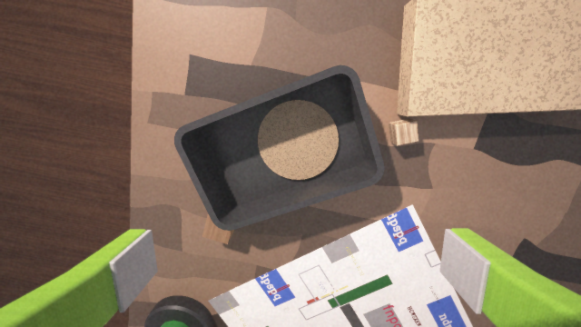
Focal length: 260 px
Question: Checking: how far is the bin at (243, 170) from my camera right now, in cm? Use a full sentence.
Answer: In camera coordinates, the bin at (243, 170) has a depth of 29.5 centimeters.

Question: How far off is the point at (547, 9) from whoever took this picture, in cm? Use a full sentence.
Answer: The point at (547, 9) has a depth from the camera of 21.6 centimeters.

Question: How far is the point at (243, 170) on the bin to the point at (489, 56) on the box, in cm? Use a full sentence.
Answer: The straight-line distance between the point at (243, 170) on the bin and the point at (489, 56) on the box is 26.2 centimeters.

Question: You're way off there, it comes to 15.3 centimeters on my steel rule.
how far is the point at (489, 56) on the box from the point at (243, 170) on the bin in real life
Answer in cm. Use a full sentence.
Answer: A string stretched from the point at (243, 170) on the bin to the point at (489, 56) on the box would measure 15.3 centimeters.

